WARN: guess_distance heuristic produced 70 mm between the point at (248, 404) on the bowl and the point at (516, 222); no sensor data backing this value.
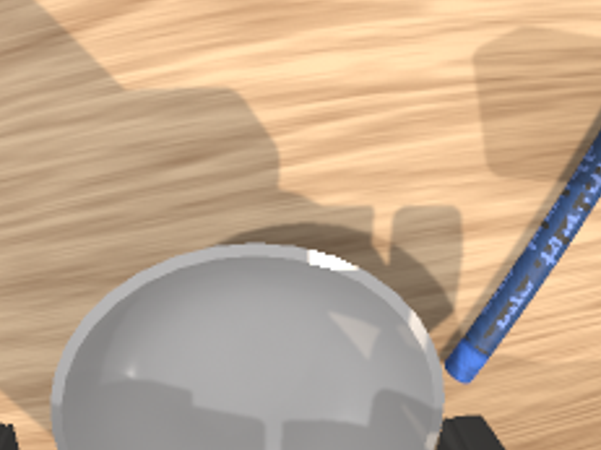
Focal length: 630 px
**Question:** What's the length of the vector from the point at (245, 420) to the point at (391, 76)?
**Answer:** ~107 mm

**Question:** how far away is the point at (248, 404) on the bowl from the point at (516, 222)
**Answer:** ~95 mm

